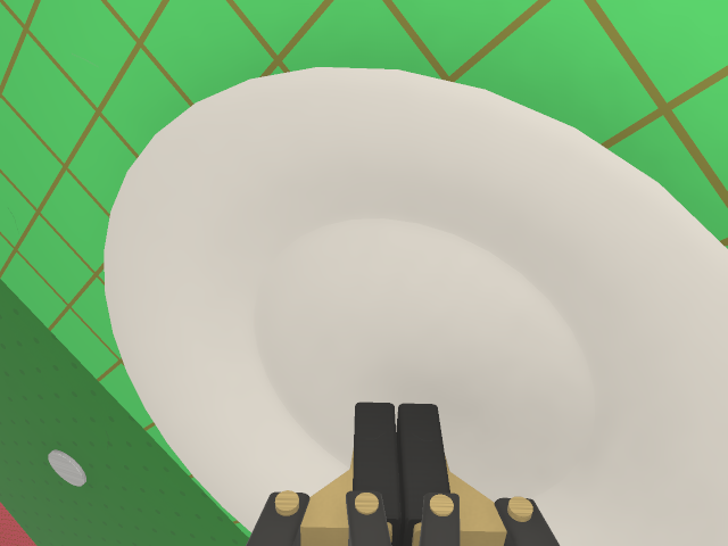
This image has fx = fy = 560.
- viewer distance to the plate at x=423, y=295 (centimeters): 13.3
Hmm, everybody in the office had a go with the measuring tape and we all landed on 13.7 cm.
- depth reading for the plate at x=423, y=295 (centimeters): 13.7
